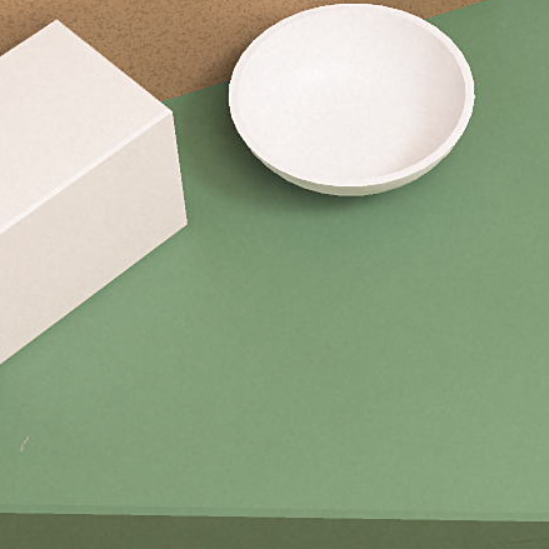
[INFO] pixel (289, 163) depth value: 694 mm
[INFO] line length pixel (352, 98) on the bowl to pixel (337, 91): 6 mm
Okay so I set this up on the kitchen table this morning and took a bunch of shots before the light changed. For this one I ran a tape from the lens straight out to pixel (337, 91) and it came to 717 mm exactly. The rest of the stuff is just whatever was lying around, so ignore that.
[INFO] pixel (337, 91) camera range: 717 mm
